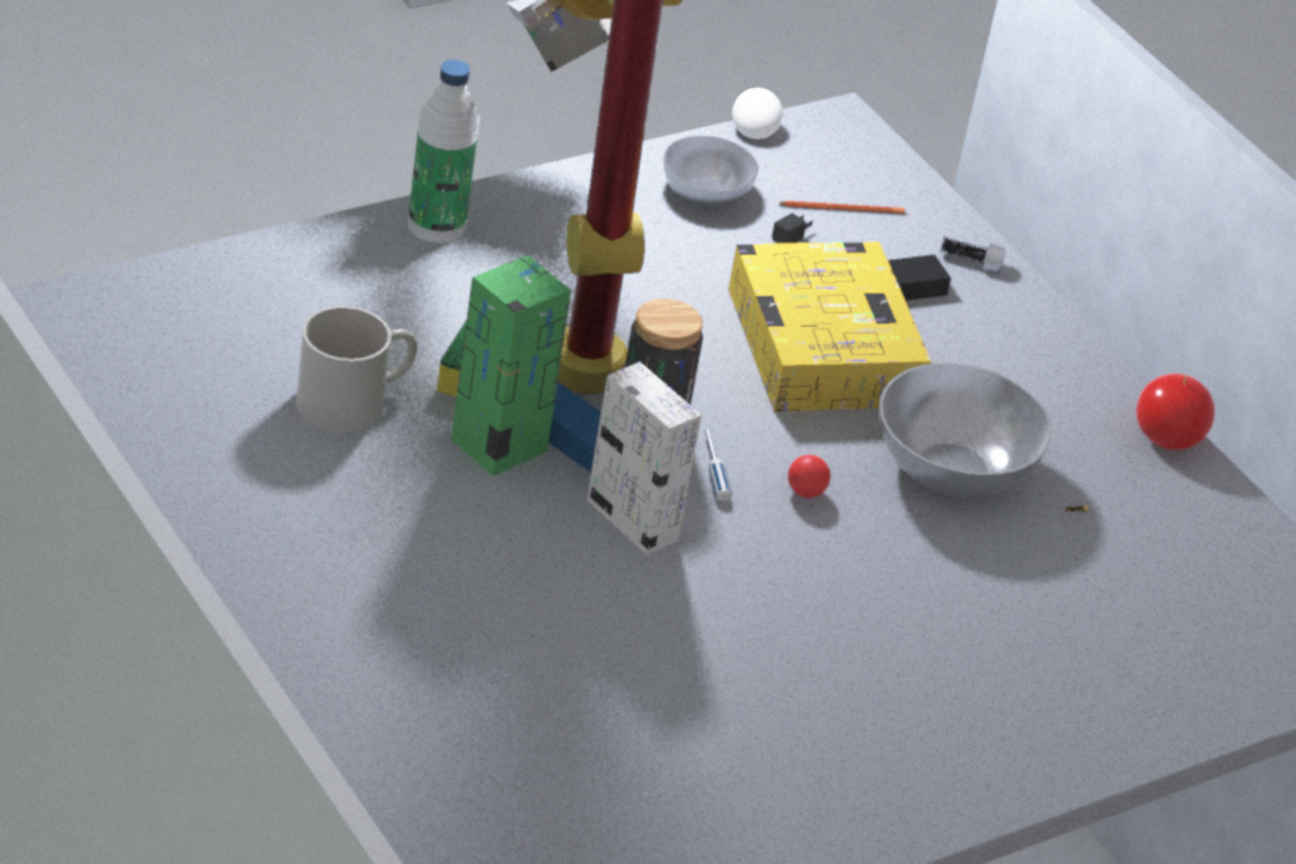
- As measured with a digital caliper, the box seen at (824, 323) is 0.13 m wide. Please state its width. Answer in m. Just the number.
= 0.13
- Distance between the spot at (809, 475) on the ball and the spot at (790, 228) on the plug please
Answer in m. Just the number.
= 0.32
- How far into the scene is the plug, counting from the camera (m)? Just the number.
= 2.77
